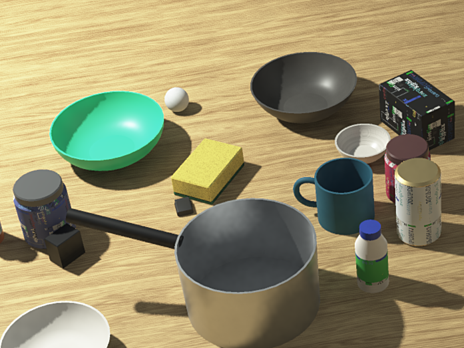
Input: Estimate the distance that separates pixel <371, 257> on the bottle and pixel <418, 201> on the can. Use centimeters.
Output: 12 cm
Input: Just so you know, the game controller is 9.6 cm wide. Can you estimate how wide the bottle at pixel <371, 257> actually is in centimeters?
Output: 4 cm
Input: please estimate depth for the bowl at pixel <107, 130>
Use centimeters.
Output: 222 cm
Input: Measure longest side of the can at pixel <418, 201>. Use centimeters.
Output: 13 cm
